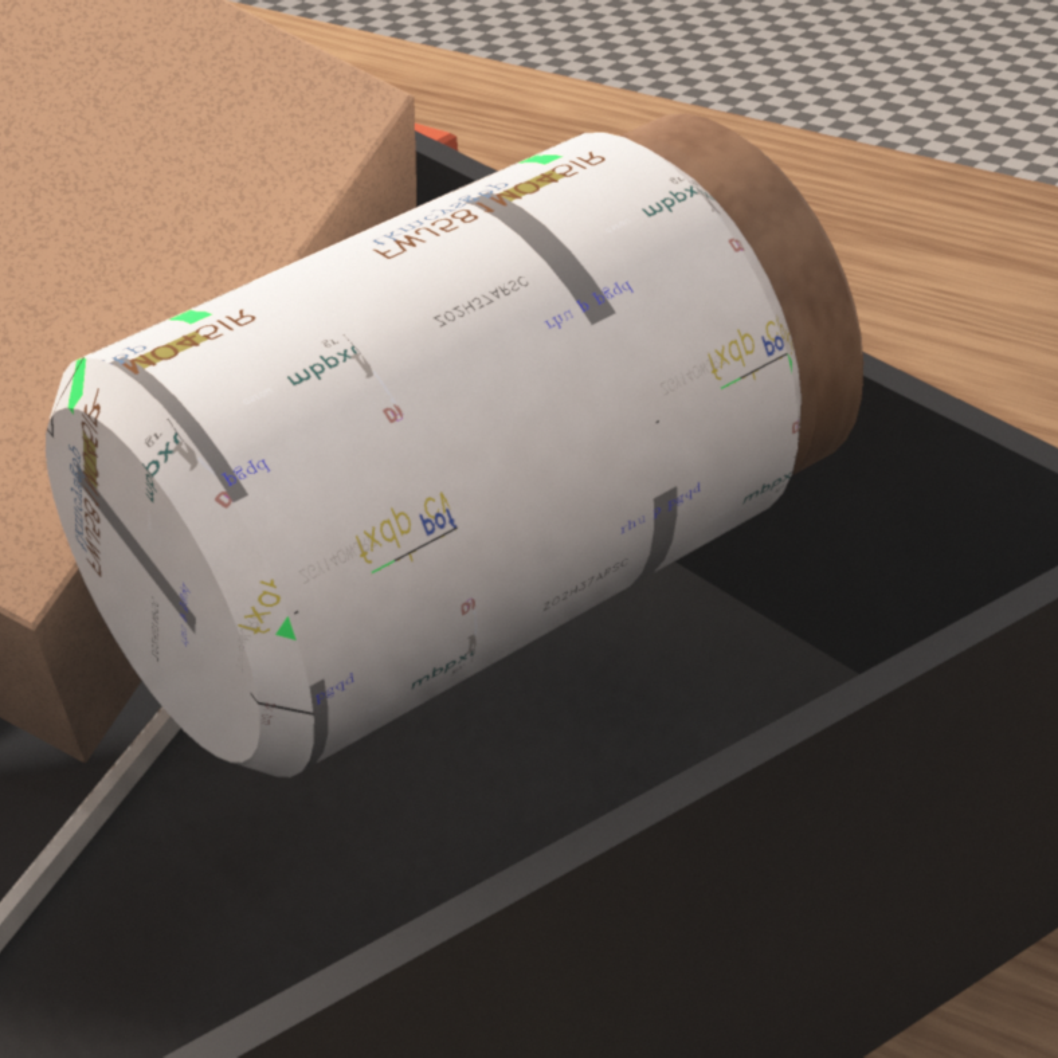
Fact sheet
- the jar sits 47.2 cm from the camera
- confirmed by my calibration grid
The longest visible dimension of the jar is 16.3 cm.
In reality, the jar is 8.5 cm wide.
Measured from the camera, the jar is 47.2 cm away.
